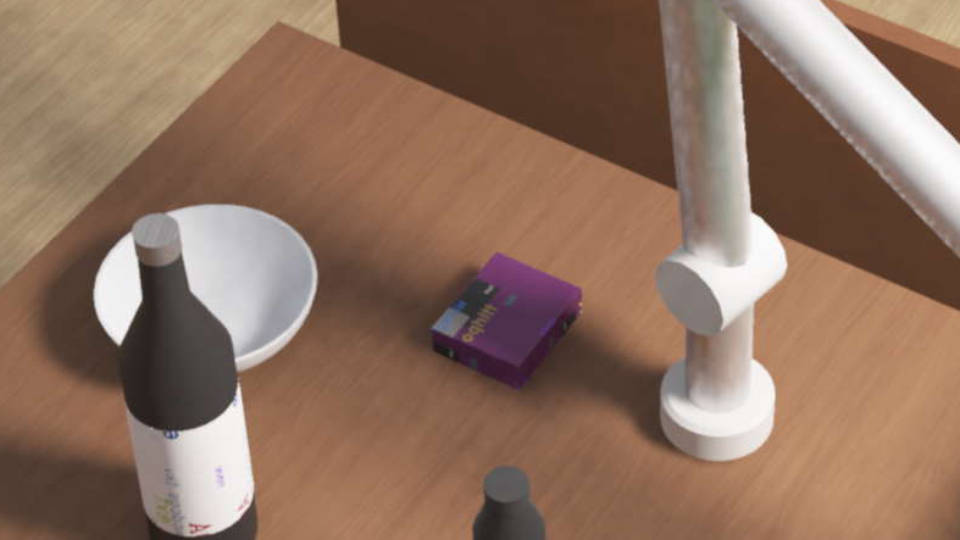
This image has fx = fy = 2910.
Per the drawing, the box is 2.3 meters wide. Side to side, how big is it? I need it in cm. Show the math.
2.3 meters can't be right, so I'll go by the picture.
Depth ≈ 215.1 cm
Endpoints: (466, 287), (548, 352)
Size in the image = sqrt((548 - 466)^2 + (352 - 287)^2) = 105 px
True size = depth * size in the image / focal length = 215.1 * 105 / 2910 = 7.8 cm
